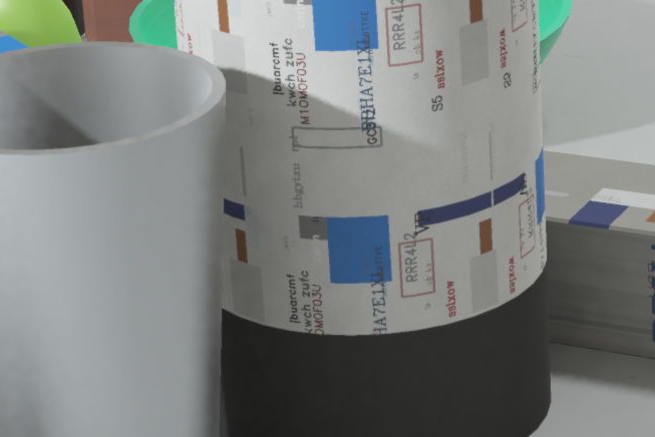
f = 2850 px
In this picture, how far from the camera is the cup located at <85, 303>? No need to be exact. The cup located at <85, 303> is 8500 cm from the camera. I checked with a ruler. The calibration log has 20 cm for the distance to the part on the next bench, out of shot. That 8500 cm doesn't fit this picture. I'd estimate 61 cm.
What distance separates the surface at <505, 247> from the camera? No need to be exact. 68 cm
